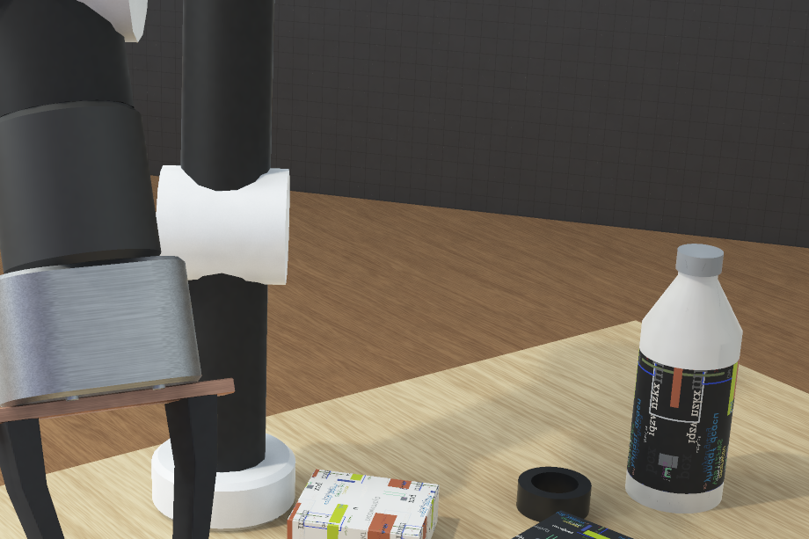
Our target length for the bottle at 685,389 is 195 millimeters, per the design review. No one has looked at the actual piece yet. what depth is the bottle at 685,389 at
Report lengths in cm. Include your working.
Real size: about 18.3 cm
Edges: (672, 512), (701, 244)
Apparent size = sqrt((701 - 672)^2 + (512 - 244)^2) = 270 px
Focal length: about 1690 px
Depth = focal length * real size / apparent size = 1690 * 18.3 / 270 = 114.5 cm
